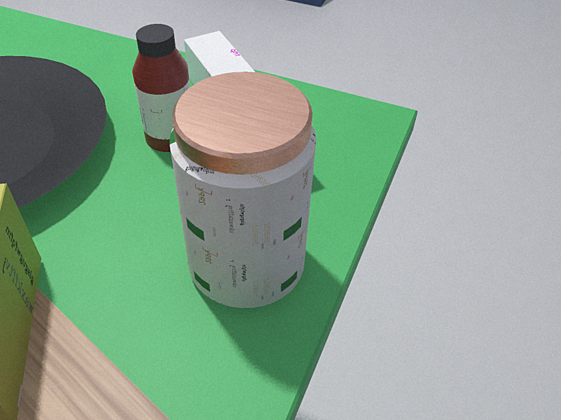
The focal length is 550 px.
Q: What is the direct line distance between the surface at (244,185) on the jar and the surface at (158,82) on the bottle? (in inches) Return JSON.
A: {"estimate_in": 7.4}
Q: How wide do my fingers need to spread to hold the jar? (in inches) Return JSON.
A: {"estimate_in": 3.2}
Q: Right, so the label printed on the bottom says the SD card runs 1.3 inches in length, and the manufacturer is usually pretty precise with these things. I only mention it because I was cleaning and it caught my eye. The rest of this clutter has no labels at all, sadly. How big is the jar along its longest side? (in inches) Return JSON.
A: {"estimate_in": 6.1}
